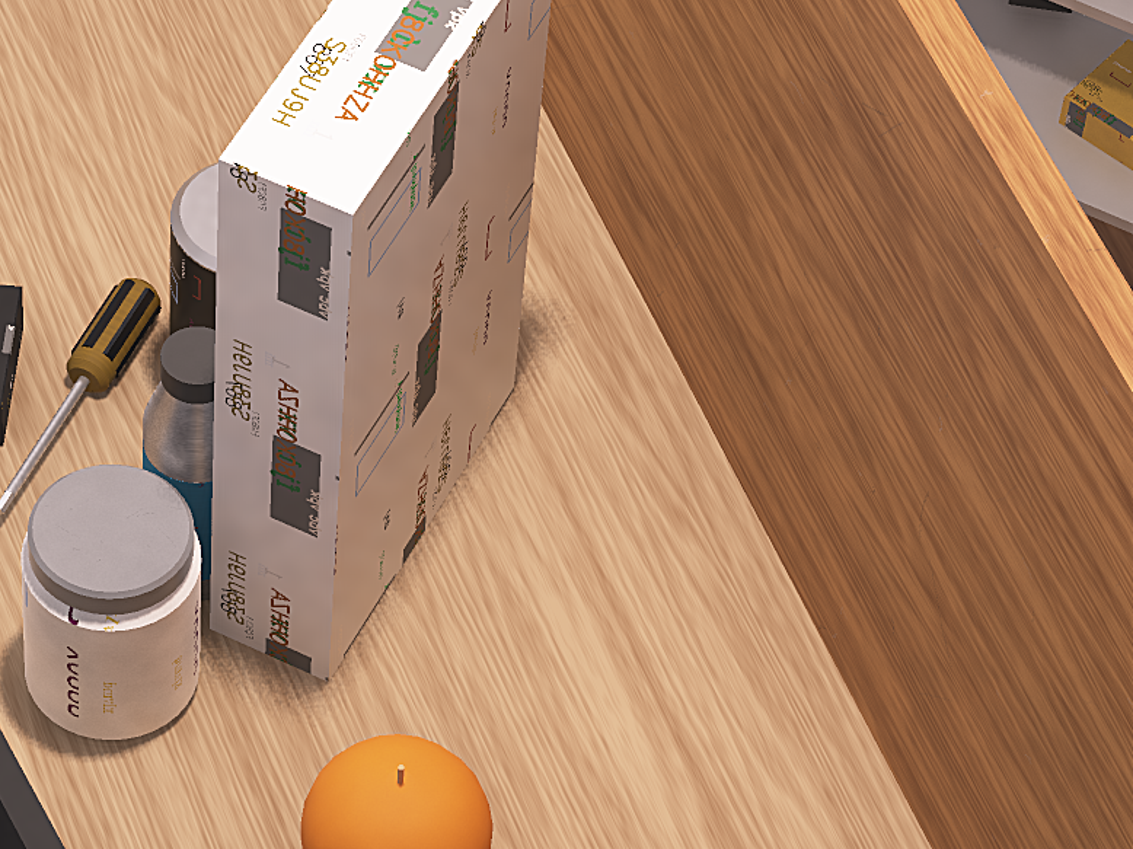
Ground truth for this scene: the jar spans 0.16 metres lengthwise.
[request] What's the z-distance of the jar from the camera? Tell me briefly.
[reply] 2.6 metres from the camera.
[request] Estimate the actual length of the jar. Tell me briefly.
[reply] 0.16 metres end to end.
